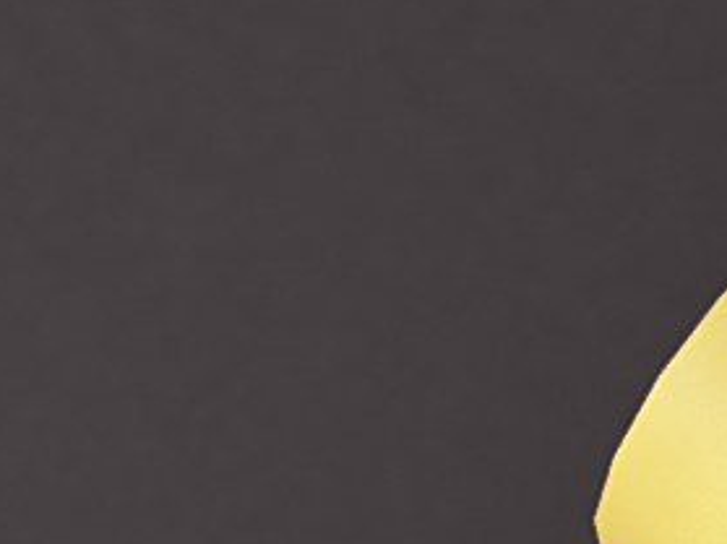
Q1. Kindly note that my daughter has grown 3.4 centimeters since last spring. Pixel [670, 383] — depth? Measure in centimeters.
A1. Looks like 74.8 centimeters.

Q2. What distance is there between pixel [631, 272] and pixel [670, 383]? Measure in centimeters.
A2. About 113.9 centimeters.

